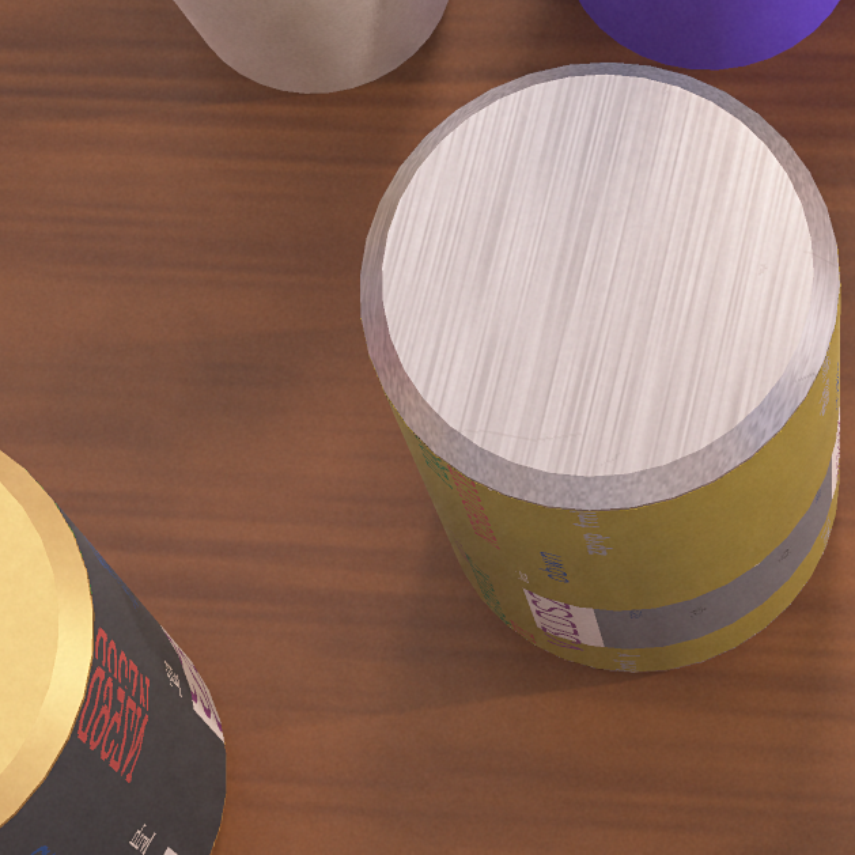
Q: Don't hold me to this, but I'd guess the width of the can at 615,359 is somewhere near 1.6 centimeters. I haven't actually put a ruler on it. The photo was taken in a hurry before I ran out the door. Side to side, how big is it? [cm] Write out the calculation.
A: Depth ≈ 44.9 cm
Endpoints: (374, 367), (839, 367)
Size in pixels = 839 − 374 = 465 px
Focal length ≈ 2920 px
True size = depth × size in pixels ÷ focal length = 44.9 × 465 ÷ 2920 = 7.2 cm
